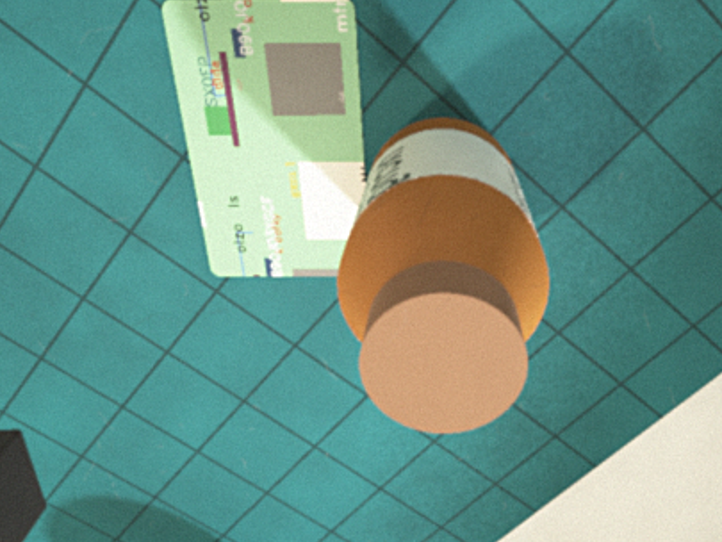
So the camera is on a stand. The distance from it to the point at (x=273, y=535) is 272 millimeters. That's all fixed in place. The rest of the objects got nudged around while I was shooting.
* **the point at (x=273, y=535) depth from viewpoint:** 272 millimeters
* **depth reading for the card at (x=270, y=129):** 193 millimeters
